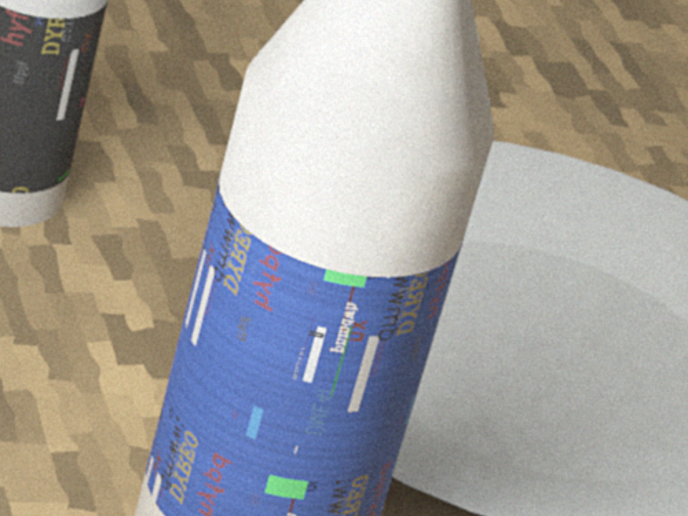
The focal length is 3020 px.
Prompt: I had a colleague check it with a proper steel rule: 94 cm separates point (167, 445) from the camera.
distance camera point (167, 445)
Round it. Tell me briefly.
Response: Using the given value, 94 cm.

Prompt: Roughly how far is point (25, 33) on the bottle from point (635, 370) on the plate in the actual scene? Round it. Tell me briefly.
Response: I get 26 cm.

